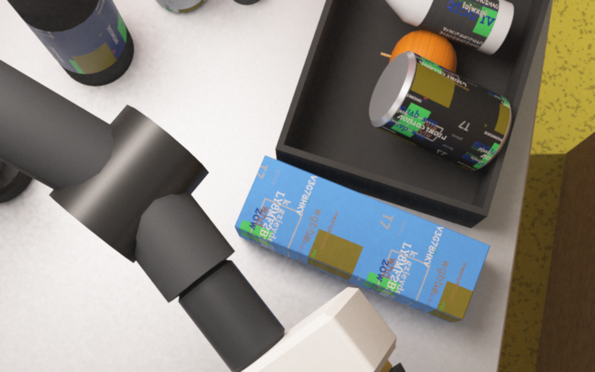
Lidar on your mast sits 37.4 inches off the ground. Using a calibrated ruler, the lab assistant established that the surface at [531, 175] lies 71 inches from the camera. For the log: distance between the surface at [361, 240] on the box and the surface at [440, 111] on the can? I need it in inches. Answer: 5.2 inches
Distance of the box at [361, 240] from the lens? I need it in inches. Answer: 30.3 inches
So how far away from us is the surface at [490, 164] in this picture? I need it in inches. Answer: 31.7 inches
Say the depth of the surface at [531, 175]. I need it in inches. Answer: 71 inches
